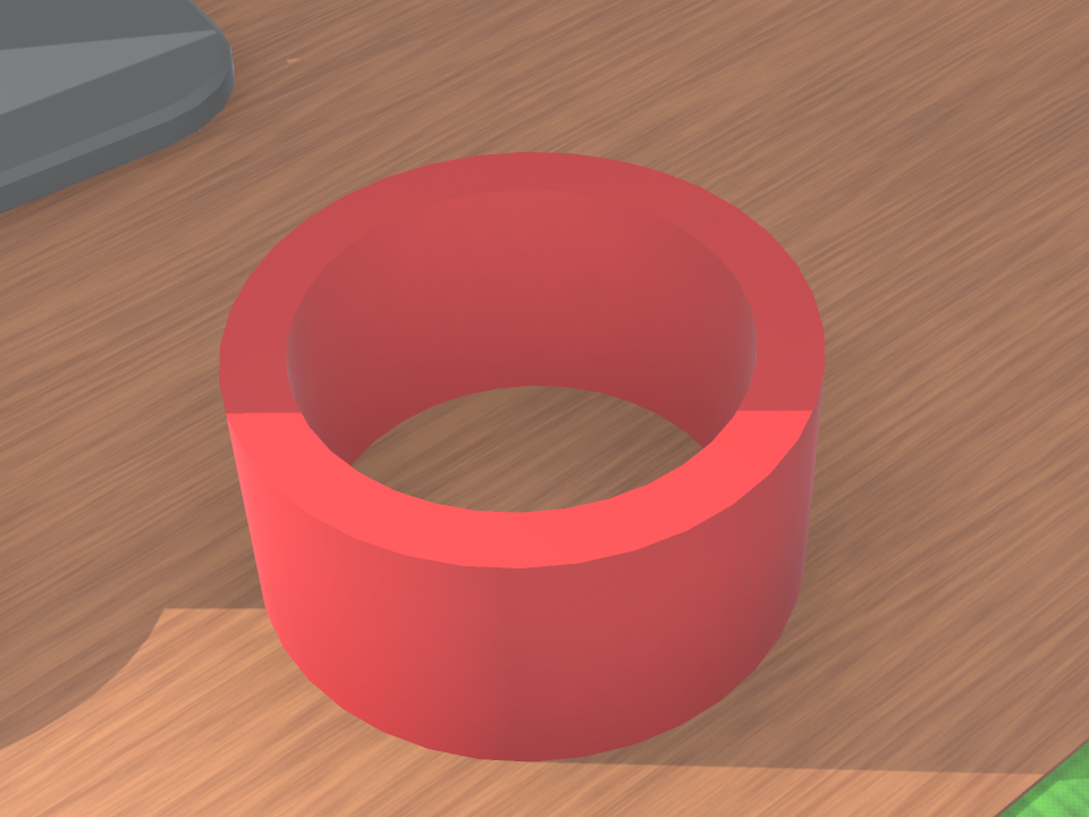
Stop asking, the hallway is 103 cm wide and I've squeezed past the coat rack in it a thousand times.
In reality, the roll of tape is 9 cm wide.
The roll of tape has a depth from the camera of 29 cm.
